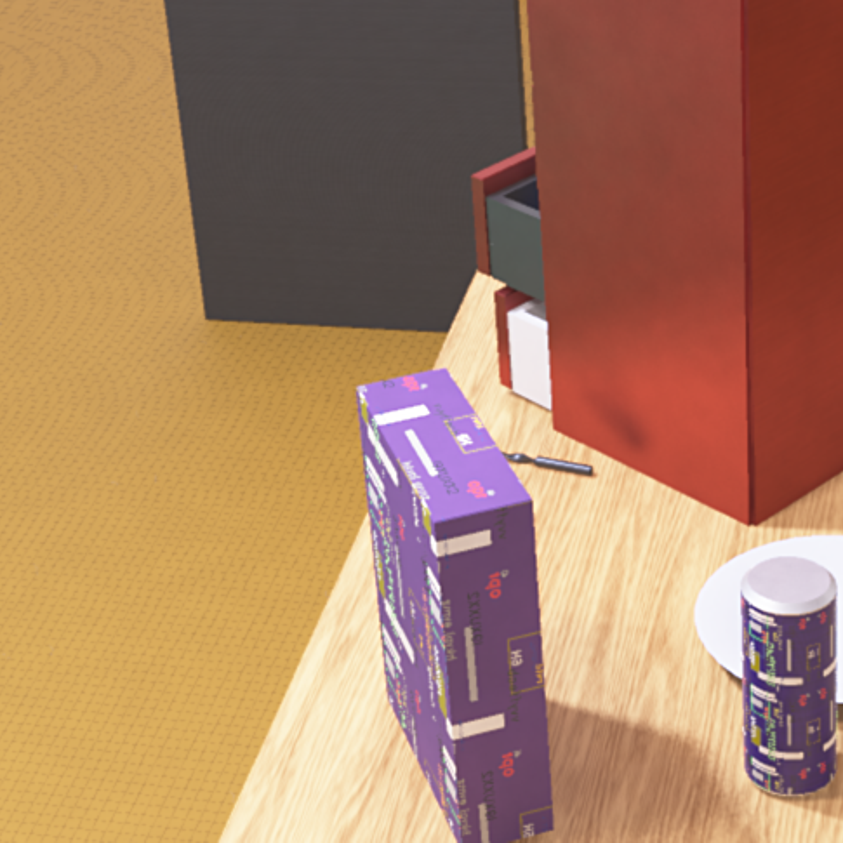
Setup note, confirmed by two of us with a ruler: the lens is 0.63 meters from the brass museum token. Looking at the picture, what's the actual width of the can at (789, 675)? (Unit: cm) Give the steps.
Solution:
Distance from the camera ~ 134.2 cm
Edges: (743, 677), (836, 677)
Size in the image = 836 - 743 = 93 px
Focal length ~ 2420 px
Physical size = distance from the camera * size in the image / focal length = 134.2 * 93 / 2420 = 5.2 cm
